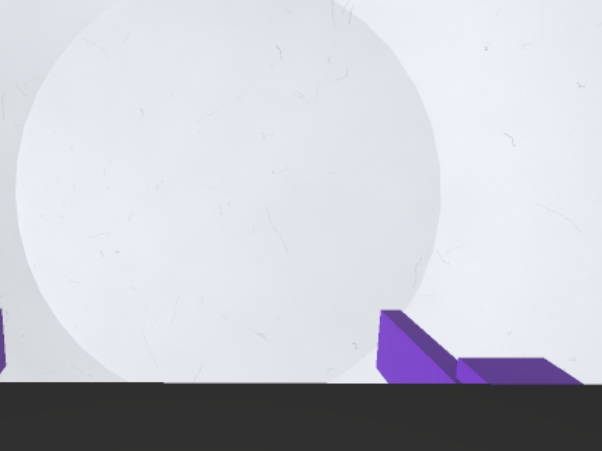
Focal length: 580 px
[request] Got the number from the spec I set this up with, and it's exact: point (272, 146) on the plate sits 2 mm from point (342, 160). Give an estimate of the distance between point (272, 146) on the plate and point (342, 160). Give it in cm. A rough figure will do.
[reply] It looks closer to 2 centimeters, so I'd double-check that 2 mm.
